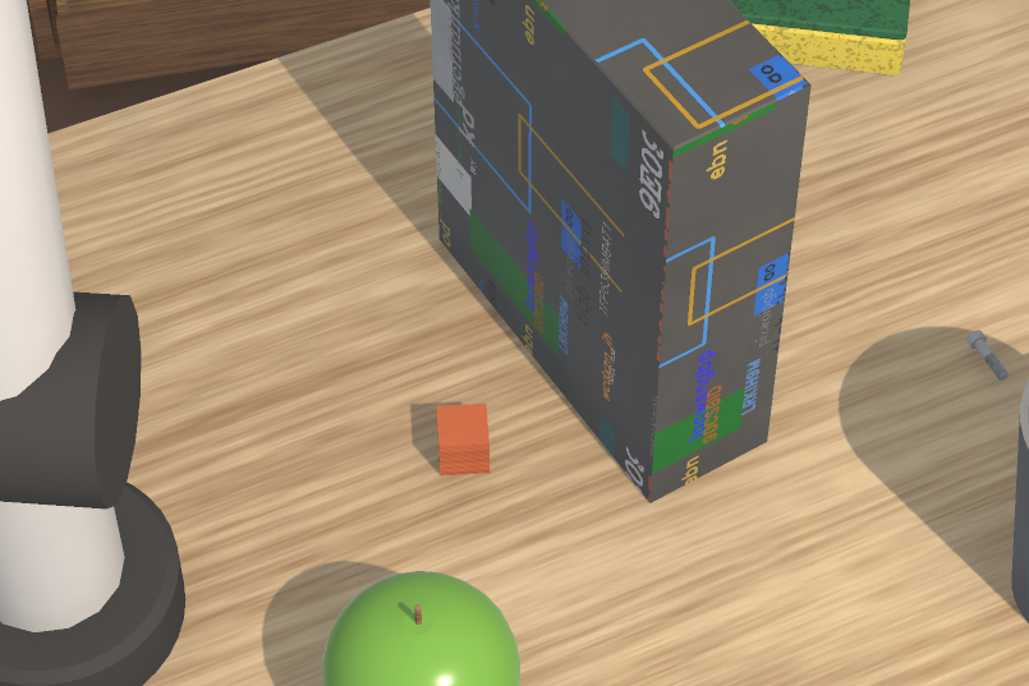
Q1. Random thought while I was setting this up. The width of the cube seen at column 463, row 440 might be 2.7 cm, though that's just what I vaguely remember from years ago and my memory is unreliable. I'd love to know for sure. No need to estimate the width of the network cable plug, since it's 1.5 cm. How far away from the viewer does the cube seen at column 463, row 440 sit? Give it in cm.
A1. 106.7 cm.

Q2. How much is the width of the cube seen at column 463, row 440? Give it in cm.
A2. That'd be about 2.1 cm.

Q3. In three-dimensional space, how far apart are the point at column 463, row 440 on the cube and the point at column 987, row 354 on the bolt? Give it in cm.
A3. About 23.4 cm.

